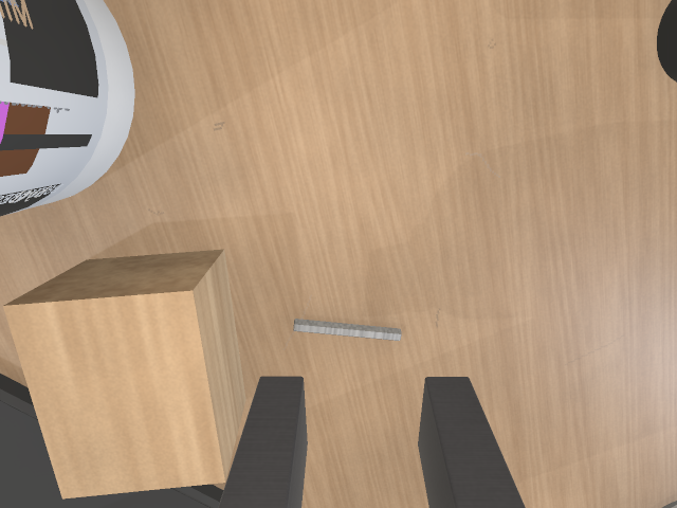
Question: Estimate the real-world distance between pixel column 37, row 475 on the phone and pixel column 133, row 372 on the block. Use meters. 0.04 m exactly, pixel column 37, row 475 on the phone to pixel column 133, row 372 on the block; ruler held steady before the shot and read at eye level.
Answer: 0.04 m.

